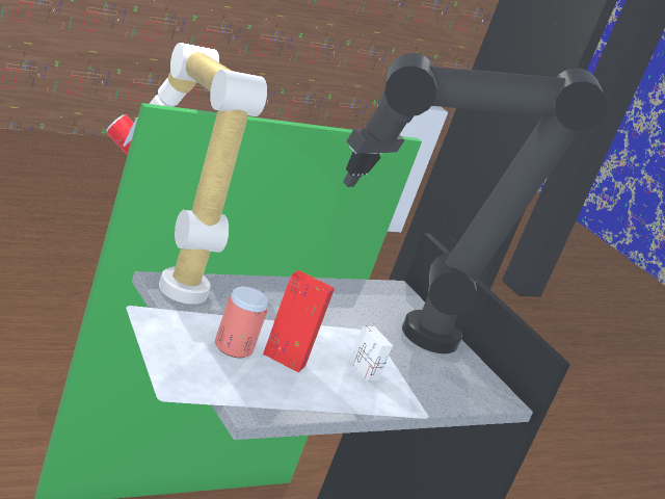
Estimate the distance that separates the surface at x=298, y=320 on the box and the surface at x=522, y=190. Approximately 0.56 m
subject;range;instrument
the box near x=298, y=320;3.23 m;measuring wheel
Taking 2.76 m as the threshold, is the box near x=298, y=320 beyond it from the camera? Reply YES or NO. YES
